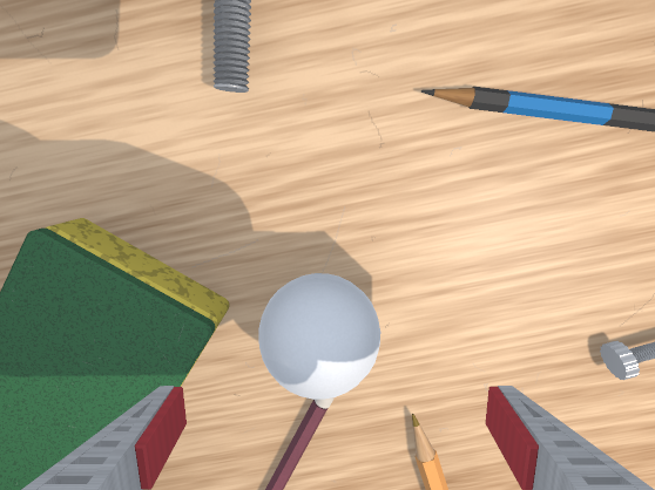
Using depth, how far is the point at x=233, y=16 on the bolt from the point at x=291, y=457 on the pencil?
17.1cm.

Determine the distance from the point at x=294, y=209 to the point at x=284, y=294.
3.7cm.

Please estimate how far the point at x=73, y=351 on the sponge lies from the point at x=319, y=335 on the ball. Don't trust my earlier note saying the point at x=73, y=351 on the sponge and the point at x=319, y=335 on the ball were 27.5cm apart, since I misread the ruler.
8.7cm.

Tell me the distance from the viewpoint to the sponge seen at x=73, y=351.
13cm.

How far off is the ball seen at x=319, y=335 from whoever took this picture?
11.3cm.

